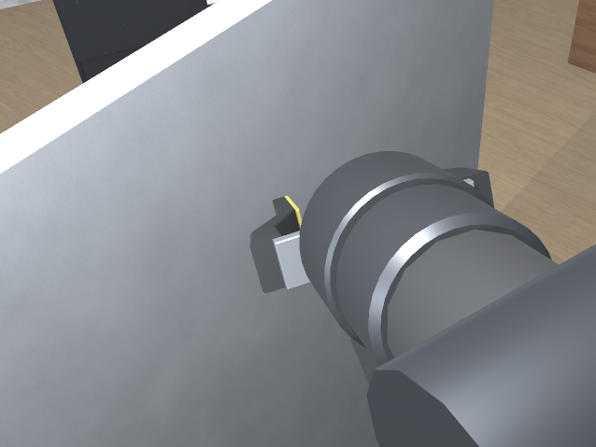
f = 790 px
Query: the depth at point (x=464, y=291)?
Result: 206 millimeters.
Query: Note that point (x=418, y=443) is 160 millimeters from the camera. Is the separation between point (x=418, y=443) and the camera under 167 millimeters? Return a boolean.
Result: True
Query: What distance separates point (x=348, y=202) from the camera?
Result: 262 millimeters.
